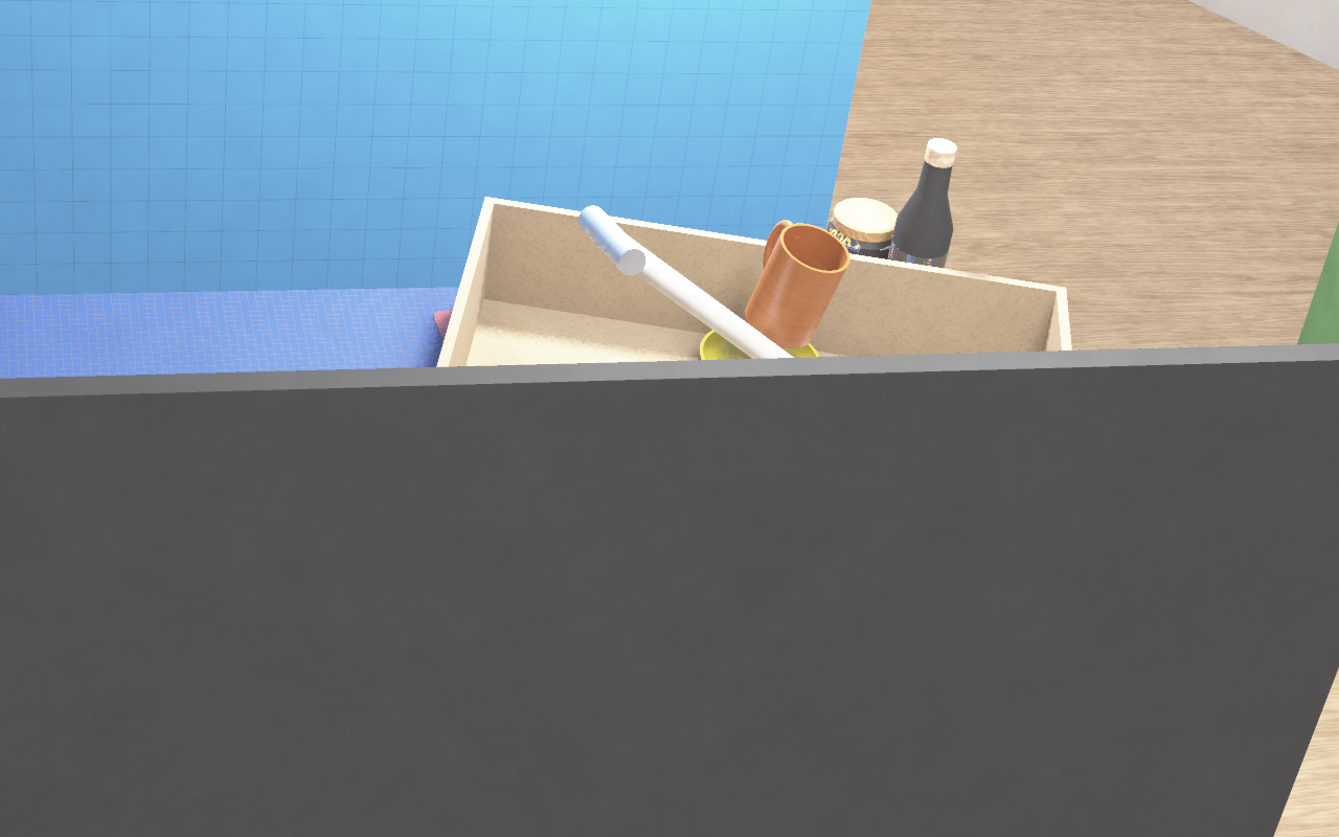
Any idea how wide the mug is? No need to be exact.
approx. 7 centimeters

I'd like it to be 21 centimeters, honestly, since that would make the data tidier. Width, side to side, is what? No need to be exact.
approx. 7 centimeters

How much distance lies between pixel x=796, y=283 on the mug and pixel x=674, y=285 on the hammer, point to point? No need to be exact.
approx. 13 centimeters

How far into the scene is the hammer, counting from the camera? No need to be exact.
approx. 232 centimeters

